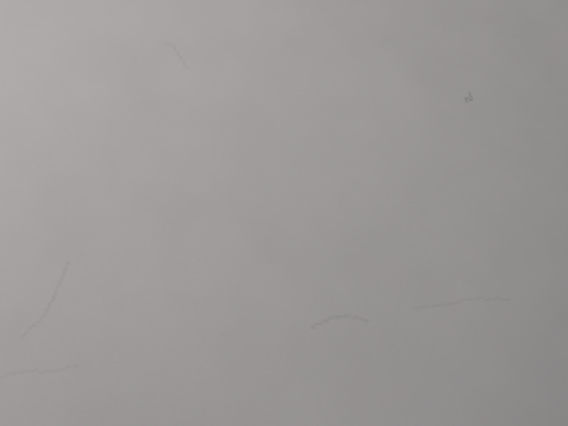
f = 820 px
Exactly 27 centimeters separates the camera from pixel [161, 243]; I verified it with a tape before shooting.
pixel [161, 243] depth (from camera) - 27 centimeters.
